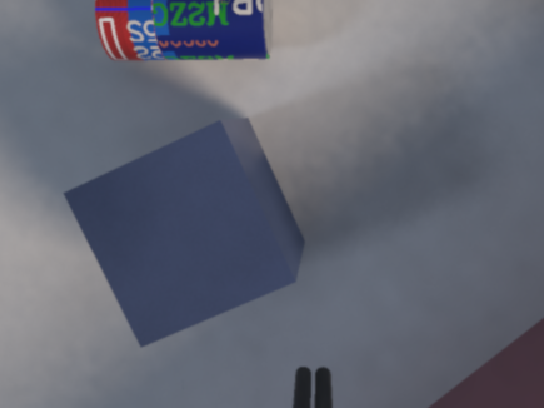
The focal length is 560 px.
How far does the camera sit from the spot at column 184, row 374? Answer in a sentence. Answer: It's about 21 centimetres away.
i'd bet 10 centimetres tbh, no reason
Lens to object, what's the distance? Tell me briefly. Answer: Approximately 21 centimetres.
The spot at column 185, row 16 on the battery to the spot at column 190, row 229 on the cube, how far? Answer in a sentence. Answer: They're about 6.3 centimetres apart.
